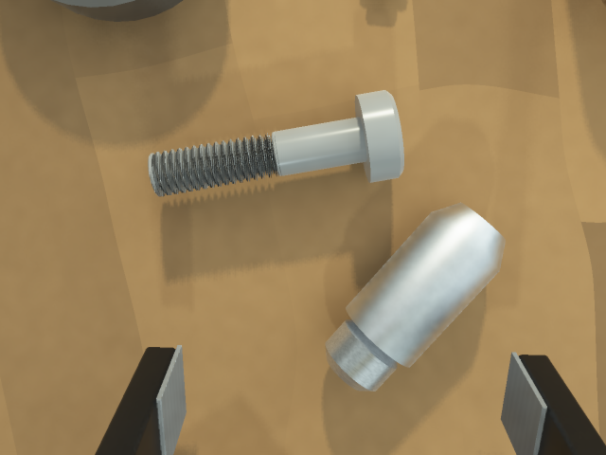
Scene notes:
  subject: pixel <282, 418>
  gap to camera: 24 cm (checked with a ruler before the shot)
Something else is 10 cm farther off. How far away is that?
34 cm

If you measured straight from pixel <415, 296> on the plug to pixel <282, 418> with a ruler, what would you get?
8.2 cm

